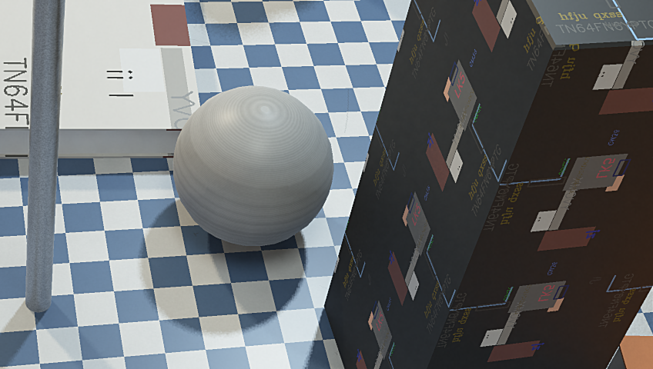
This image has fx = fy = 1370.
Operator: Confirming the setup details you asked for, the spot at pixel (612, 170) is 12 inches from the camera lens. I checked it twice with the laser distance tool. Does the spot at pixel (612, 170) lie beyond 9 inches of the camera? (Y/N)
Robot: Y
